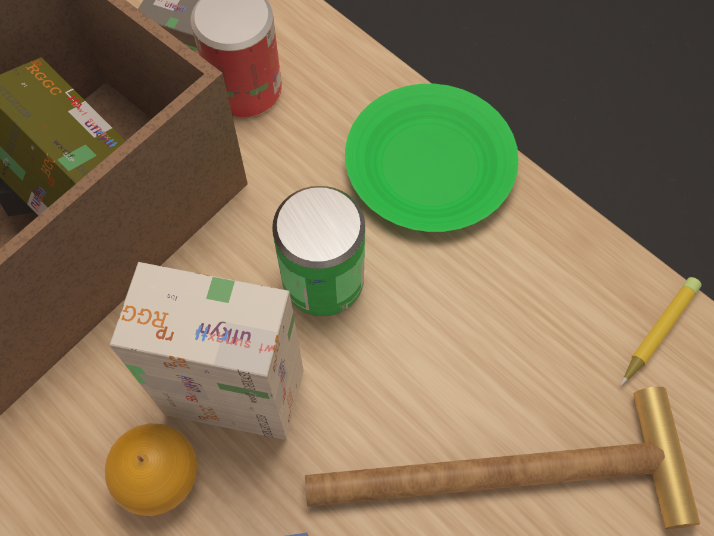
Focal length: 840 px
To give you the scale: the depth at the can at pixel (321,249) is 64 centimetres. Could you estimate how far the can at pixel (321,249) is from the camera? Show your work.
Distance from the camera ≈ 64.0 cm (as stated)
Answer: 64.0 cm
